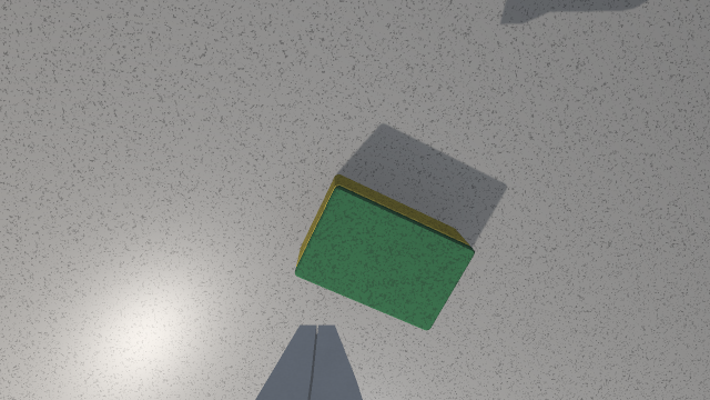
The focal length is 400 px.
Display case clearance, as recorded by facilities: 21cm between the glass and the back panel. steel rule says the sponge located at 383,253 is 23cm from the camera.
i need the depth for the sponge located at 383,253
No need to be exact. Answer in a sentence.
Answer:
That's 23cm.
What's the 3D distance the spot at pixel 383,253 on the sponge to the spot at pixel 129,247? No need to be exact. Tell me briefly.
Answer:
Straight line: 17cm.
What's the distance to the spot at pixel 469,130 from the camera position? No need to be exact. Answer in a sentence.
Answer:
It's 25cm away.
